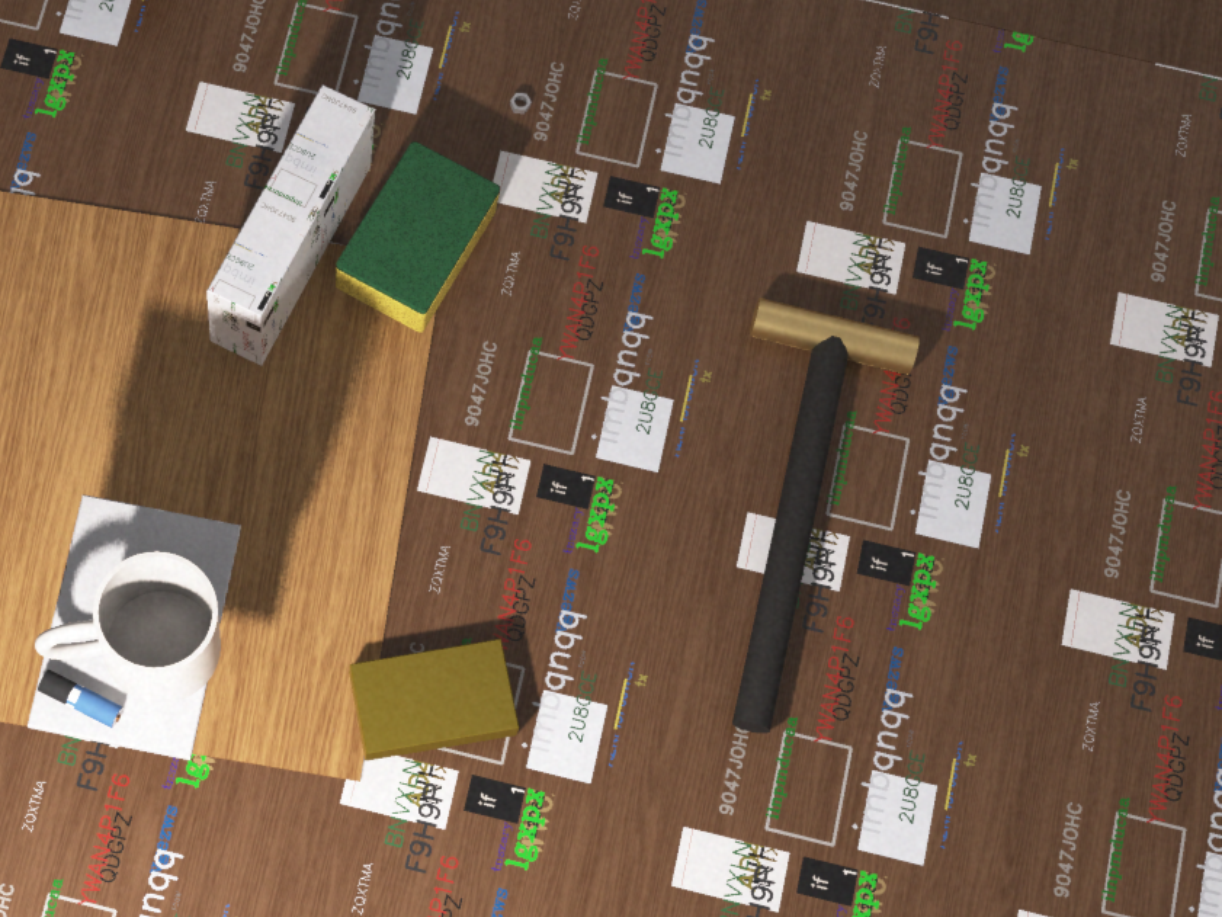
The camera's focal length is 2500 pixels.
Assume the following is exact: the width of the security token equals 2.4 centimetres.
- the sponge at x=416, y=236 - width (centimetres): 7
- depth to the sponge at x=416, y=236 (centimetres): 170
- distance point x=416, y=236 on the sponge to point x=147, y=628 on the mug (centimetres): 37
